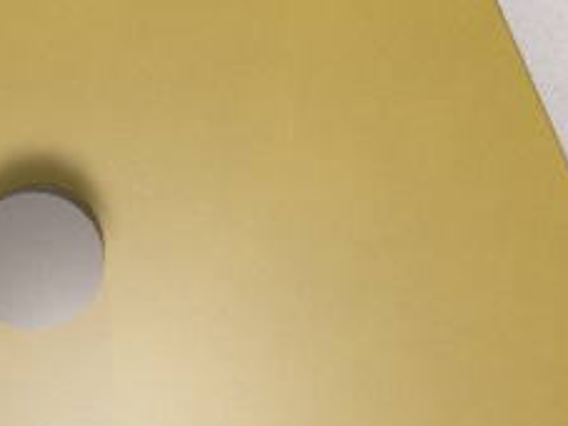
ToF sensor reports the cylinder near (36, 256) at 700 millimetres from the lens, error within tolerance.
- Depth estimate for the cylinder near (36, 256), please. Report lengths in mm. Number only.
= 700
